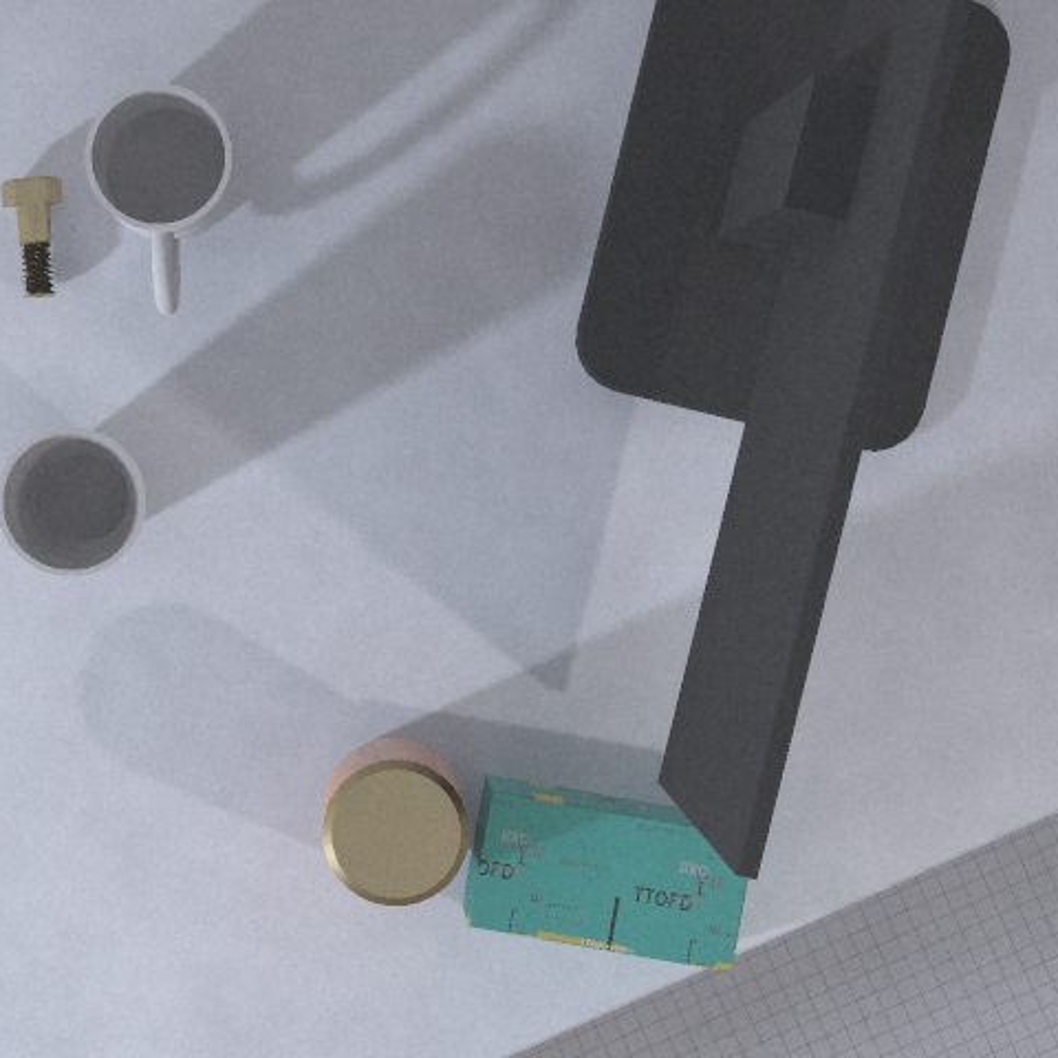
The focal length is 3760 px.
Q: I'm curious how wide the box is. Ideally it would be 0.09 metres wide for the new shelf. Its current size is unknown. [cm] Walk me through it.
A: Depth ~ 173.1 cm
Edges: (595, 946), (621, 798)
Size in the image = sqrt((621 - 595)**2 + (946 - 798)**2) = 150 px
Actual size = depth * size in the image / focal length = 173.1 * 150 / 3760 = 6.9 cm
